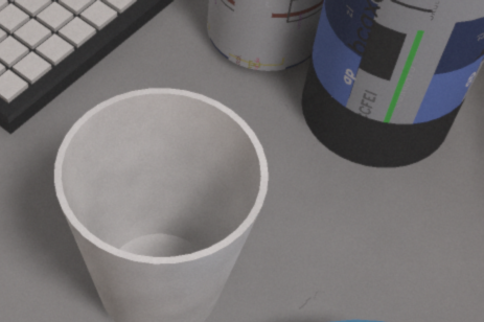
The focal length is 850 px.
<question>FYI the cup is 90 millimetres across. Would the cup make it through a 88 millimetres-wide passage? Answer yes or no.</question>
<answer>No.</answer>
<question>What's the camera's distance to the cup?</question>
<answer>The cup is at a depth of 456 millimetres.</answer>
